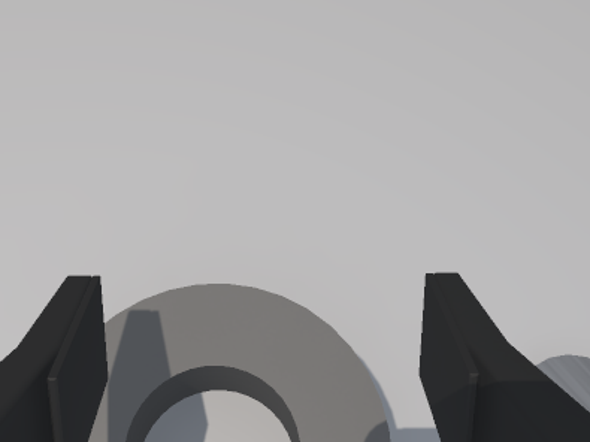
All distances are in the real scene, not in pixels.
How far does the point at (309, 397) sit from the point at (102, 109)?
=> About 3.6 in.
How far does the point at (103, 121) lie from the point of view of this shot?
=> About 8 in.
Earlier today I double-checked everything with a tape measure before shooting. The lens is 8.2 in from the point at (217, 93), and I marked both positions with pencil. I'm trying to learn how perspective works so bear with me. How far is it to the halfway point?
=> 4.1 in.
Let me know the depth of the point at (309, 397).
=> About 6.2 in.
